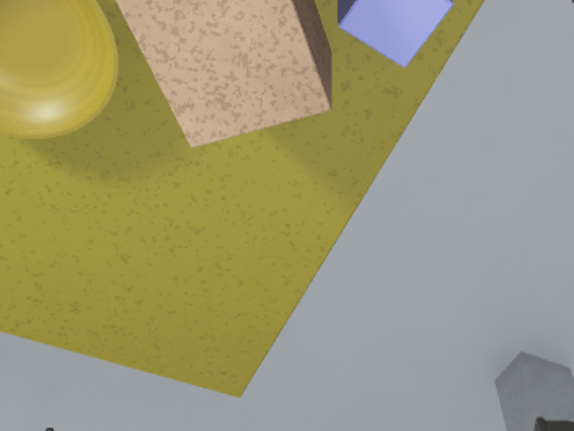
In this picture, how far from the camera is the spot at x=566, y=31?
52.6 in

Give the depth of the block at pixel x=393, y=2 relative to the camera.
16.1 in

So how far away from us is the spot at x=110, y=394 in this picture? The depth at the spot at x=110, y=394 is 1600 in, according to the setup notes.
I think there's been a mix-up: it looks like 83.4 in, not 1600 in.

